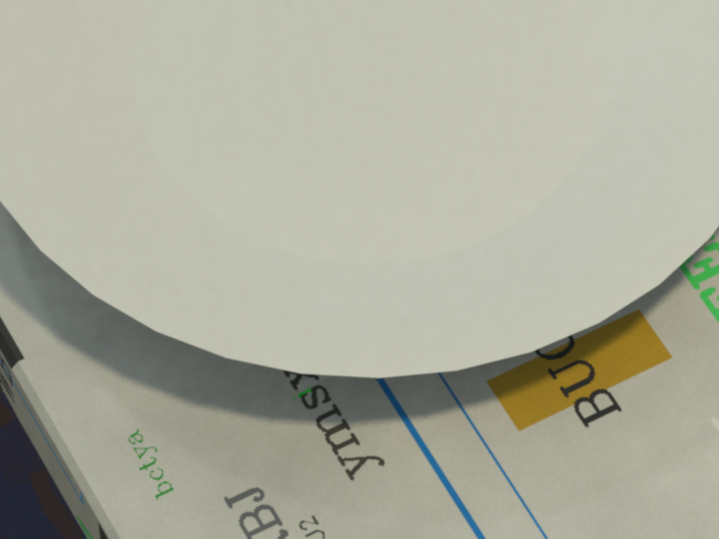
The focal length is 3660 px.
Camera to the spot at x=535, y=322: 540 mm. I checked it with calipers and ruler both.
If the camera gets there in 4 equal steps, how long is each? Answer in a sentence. That would be 135 mm.
